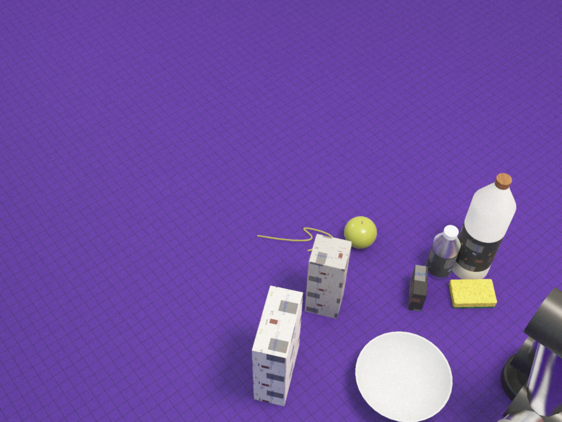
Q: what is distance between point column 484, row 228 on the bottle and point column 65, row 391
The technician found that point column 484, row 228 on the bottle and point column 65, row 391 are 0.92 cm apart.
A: About 0.92 metres, going by the photo. Is 0.92 cm a typo?
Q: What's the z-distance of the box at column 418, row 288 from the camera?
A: 1.55 metres
